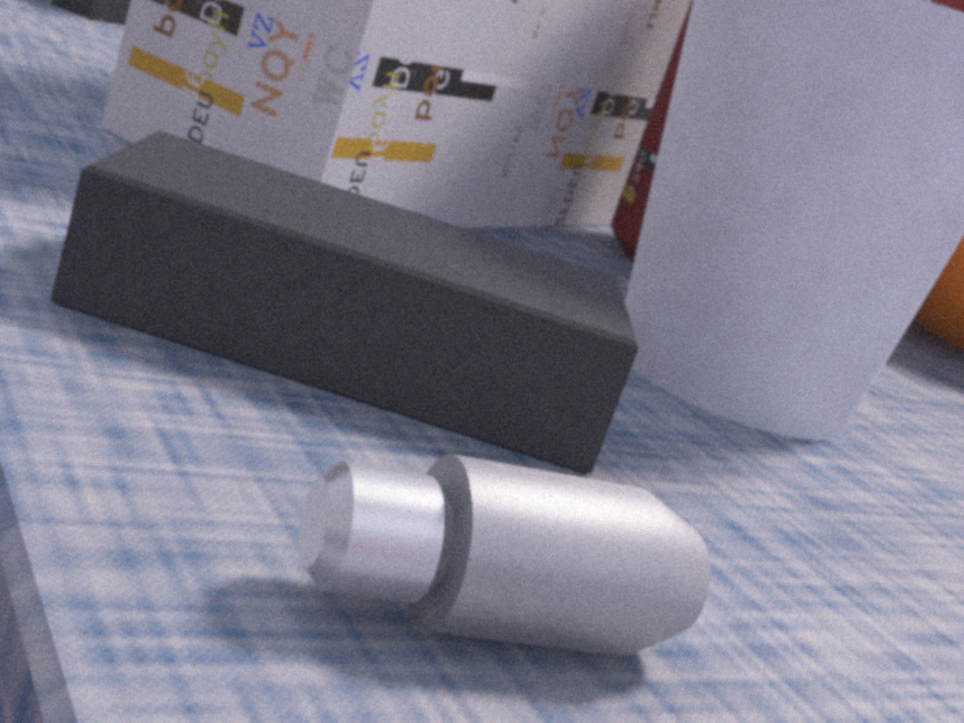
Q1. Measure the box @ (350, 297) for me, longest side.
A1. roughly 9 cm

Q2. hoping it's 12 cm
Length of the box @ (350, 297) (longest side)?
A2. roughly 9 cm

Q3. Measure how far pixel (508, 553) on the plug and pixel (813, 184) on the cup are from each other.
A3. roughly 12 cm

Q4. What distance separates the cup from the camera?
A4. roughly 23 cm

